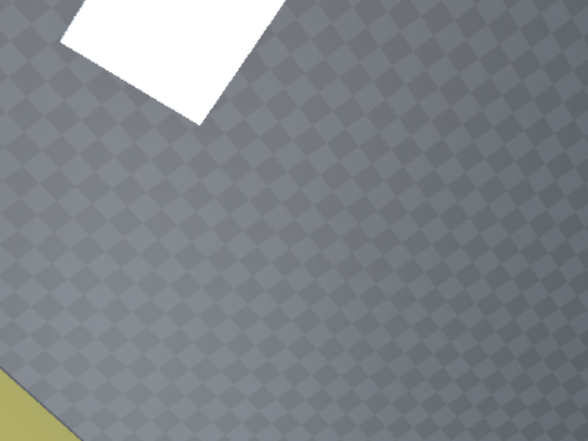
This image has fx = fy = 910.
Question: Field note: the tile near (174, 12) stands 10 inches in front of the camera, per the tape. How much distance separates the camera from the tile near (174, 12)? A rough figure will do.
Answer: 10 inches

